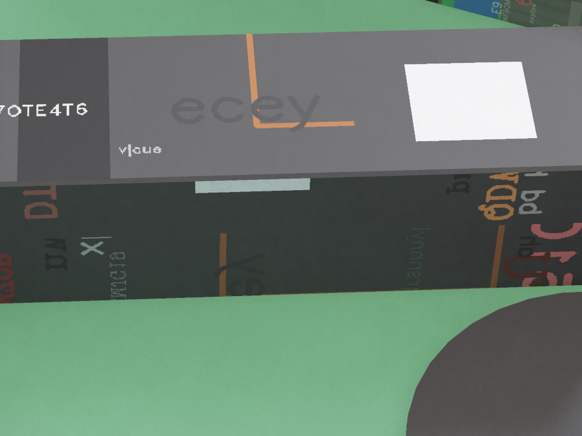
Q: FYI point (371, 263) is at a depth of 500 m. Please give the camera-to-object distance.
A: It looks closer to 501 millimetres, so I'd double-check that 500 m.
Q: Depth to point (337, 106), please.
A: approx. 494 millimetres
